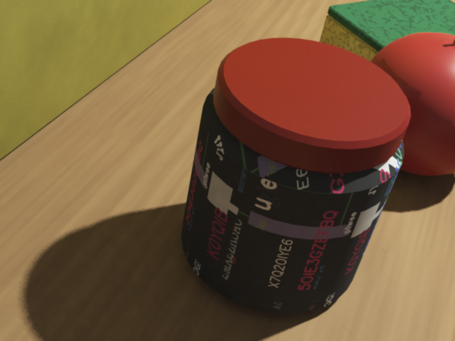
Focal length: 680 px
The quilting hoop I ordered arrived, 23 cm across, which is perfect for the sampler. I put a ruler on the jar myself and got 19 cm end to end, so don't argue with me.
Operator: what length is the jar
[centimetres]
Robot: 19 cm
